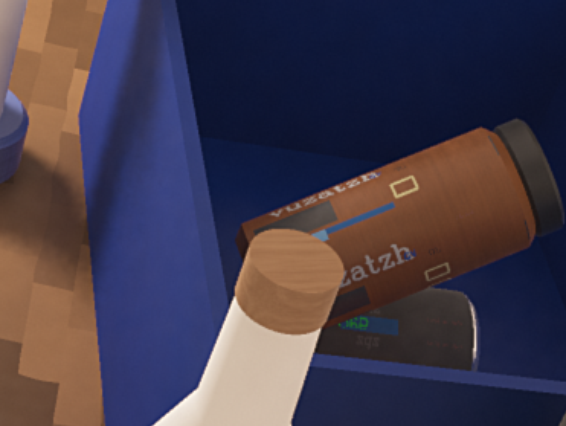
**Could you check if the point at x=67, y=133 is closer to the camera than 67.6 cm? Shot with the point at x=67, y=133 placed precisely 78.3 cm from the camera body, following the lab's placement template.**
no

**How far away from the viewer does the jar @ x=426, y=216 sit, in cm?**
60.9 cm

